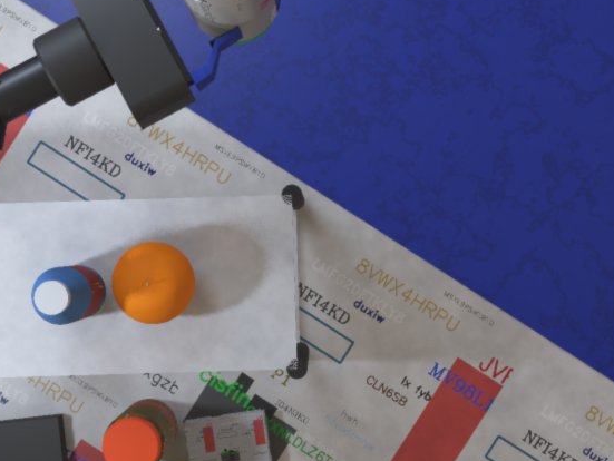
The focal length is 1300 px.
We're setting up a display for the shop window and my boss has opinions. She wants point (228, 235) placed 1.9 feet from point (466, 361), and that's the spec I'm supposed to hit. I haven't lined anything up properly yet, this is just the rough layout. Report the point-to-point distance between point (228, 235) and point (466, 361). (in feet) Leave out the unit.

1.2

